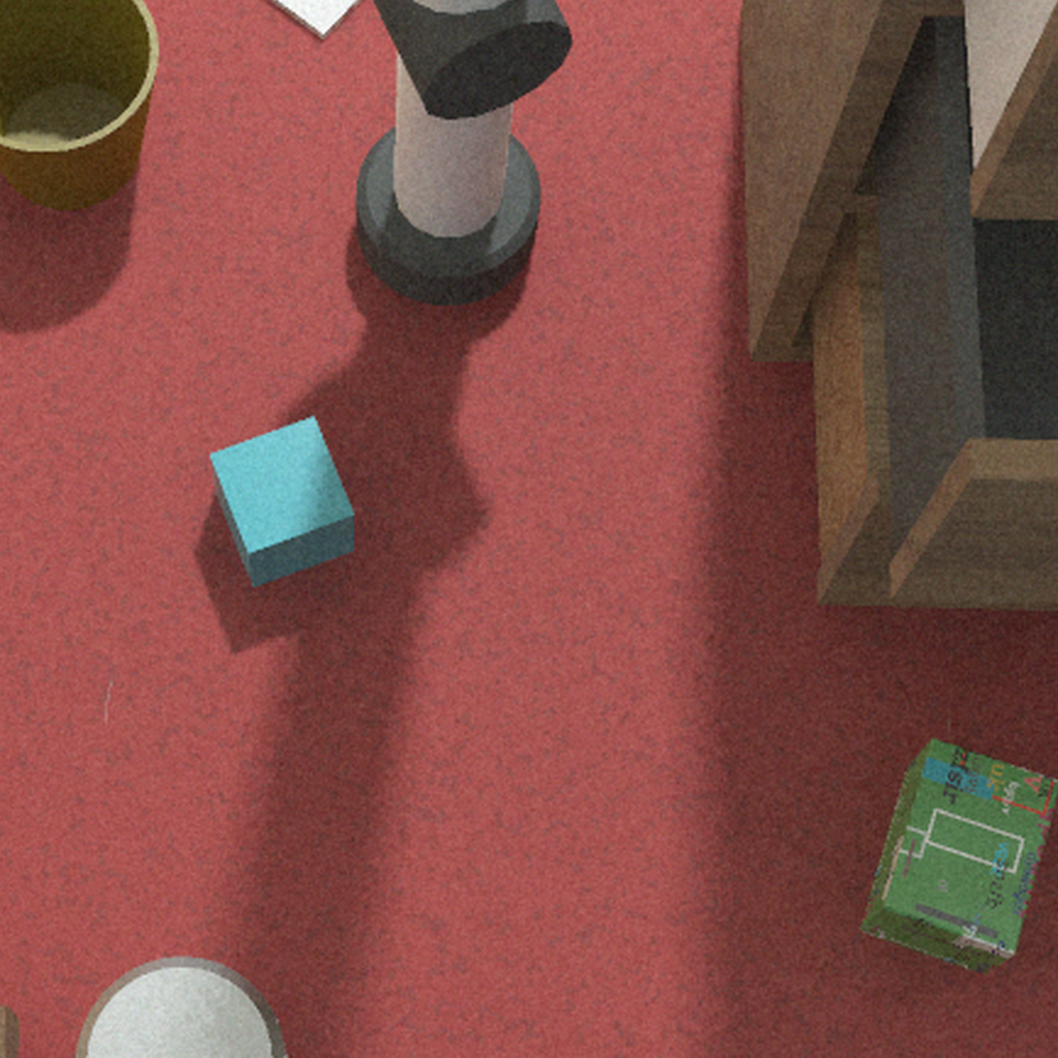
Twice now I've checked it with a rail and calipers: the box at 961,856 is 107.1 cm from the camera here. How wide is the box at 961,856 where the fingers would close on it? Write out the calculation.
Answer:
Depth = 107.1 cm (given)
Endpoints: (887, 835), (1035, 878)
Size in the image = sqrt((1035 - 887)^2 + (878 - 835)^2) = 154 px
Focal length: about 2550 px
True size = depth * size in the image / focal length = 107.1 * 154 / 2550 = 6.5 cm
